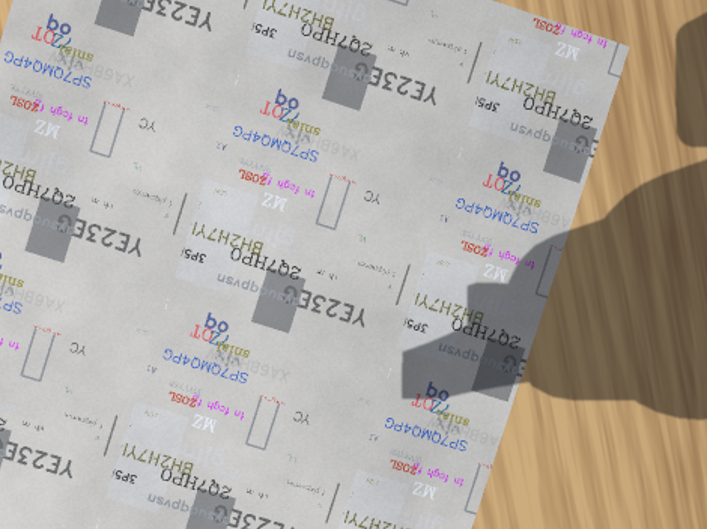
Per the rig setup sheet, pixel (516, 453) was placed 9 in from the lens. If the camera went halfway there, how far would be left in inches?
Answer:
It works out to 4.5 in.
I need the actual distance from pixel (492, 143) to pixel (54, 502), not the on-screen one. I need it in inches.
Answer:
6.9 in
